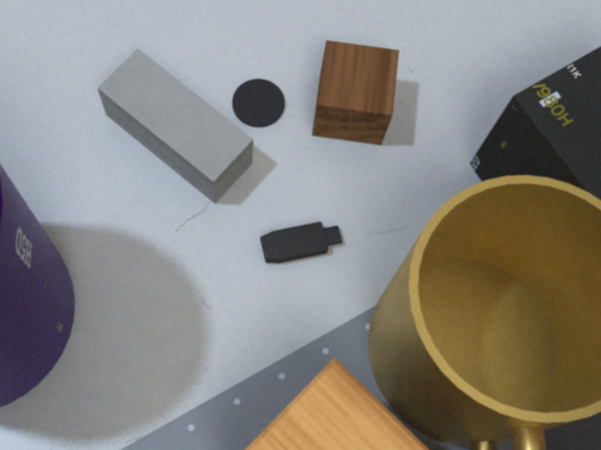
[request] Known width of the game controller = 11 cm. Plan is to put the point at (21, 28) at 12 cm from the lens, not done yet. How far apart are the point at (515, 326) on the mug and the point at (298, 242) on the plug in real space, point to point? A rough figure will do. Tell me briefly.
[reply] About 10 cm, straight-line.
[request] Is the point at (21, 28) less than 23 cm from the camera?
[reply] Nope
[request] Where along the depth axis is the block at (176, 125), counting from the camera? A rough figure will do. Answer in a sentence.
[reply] It's roughly 37 cm from the lens.
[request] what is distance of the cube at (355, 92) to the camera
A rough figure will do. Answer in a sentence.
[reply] That's 38 cm.
